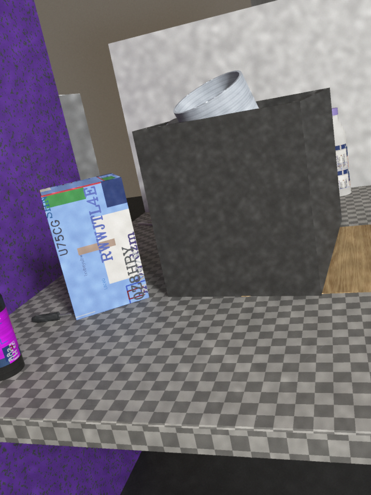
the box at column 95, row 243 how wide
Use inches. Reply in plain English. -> 4 inches, roughly.
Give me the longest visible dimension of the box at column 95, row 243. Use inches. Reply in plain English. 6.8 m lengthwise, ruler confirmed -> That 6.8 m doesn't fit this picture. I'd estimate 6.8 inches.
